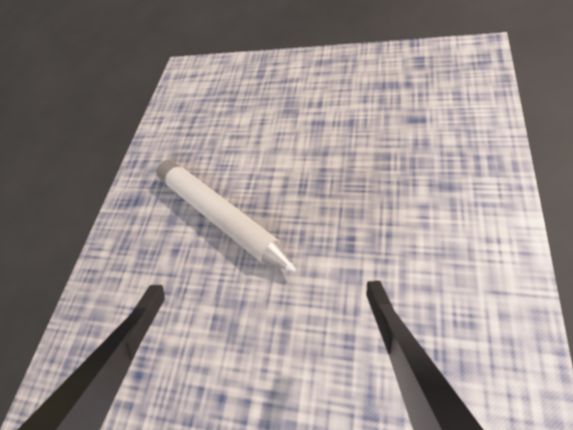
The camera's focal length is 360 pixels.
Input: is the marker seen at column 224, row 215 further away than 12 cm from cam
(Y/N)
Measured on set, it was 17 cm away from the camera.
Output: Y.
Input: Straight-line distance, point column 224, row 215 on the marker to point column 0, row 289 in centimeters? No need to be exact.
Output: About 13 cm.
